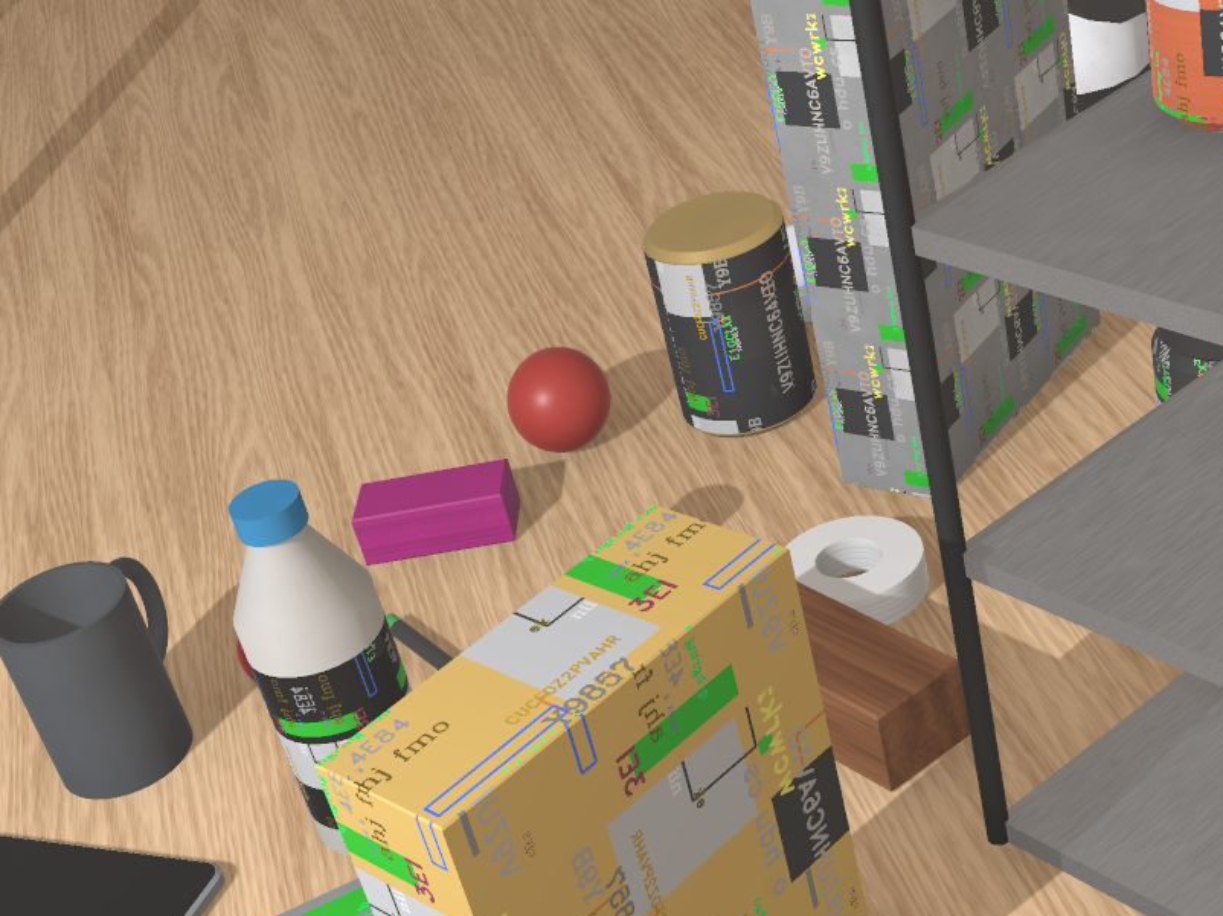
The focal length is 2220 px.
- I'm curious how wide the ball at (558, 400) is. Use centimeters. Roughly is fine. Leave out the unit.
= 6
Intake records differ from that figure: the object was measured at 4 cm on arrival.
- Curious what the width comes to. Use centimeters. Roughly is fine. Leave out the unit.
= 4
